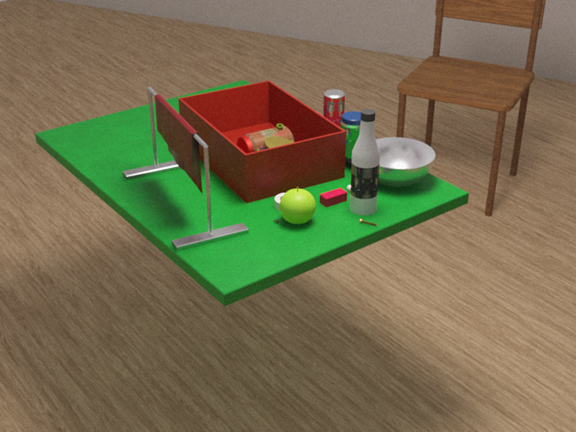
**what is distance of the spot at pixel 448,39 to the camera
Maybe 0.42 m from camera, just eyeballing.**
About 4.61 m.

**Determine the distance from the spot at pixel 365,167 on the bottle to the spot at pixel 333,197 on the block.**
About 0.12 m.

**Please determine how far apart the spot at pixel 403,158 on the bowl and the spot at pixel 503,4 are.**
About 1.46 m.

